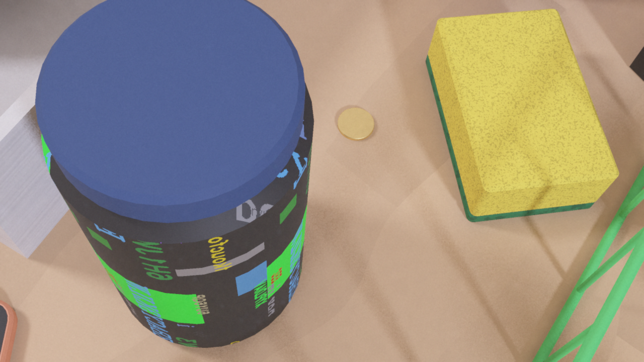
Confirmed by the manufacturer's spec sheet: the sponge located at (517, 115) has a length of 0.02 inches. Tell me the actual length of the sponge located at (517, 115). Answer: Roughly 3.9 inches. The 0.02 inches figure must have the wrong number or unit.
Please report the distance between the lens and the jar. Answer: 7.7 inches
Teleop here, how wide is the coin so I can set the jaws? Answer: 0.7 inches
